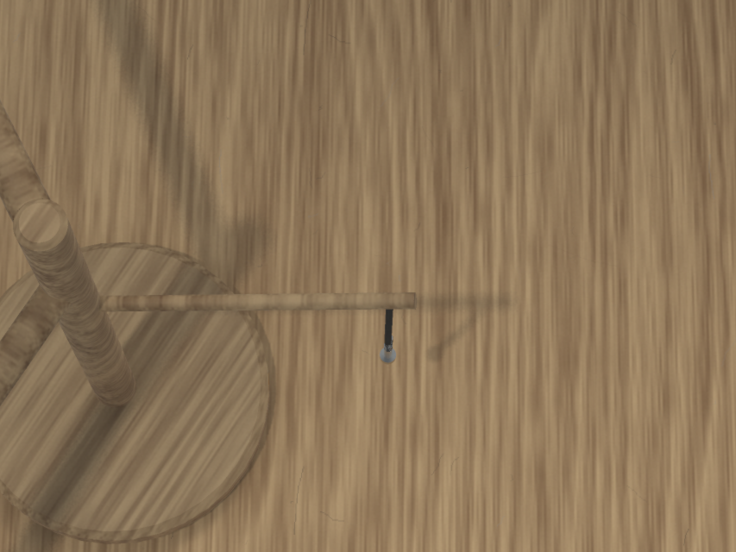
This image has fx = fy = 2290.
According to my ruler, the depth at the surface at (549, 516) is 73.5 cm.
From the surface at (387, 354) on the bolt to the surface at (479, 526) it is 8.7 cm.
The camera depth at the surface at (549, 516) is 73.5 cm.
